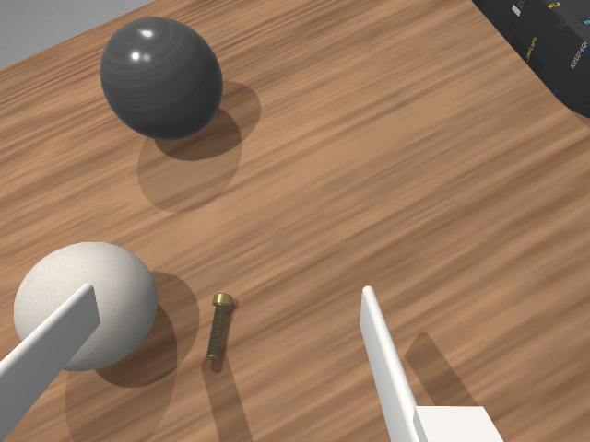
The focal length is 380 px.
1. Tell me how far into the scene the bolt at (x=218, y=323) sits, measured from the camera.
0.179 m
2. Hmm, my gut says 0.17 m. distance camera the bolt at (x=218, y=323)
0.179 m
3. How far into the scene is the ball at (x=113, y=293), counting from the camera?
0.152 m
